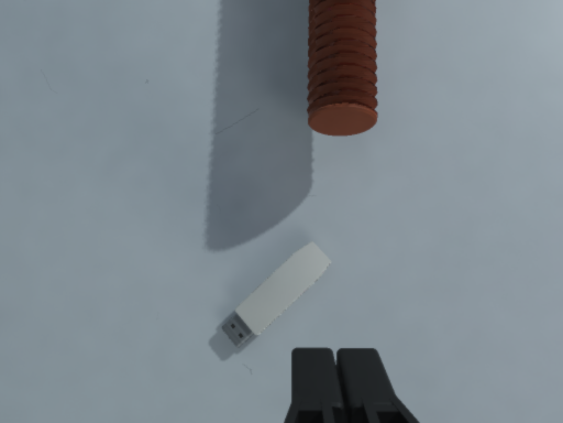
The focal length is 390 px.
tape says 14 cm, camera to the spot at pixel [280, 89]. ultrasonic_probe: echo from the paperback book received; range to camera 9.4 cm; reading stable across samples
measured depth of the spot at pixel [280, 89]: 14 cm
